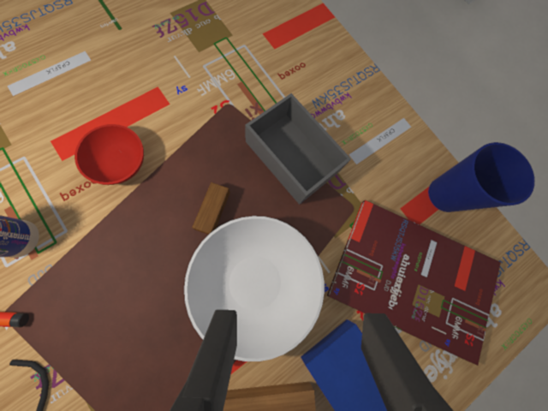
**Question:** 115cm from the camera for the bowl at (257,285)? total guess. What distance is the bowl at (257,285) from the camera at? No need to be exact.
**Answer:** ~37cm

